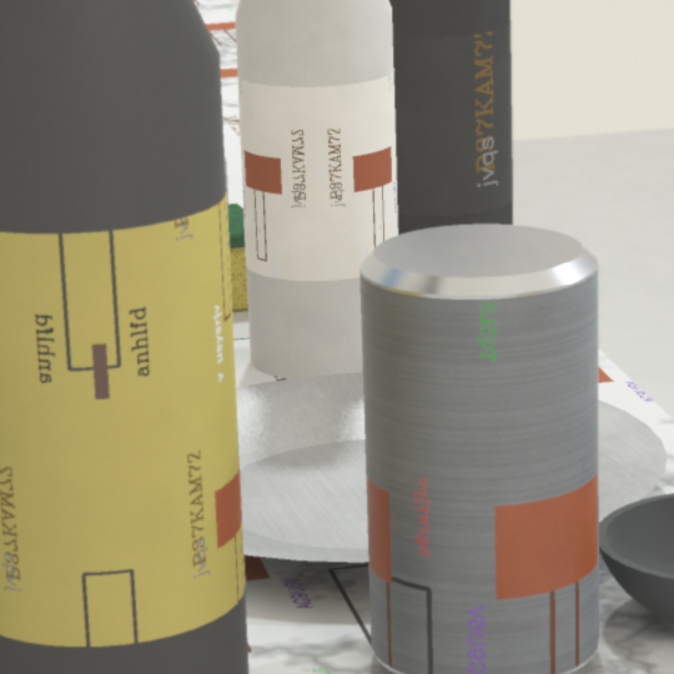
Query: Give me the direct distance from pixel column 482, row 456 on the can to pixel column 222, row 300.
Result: 0.087 m
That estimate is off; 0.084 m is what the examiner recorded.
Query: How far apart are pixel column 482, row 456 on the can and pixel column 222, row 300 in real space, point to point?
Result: 0.084 m
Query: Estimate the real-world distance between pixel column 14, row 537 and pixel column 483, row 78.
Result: 0.457 m
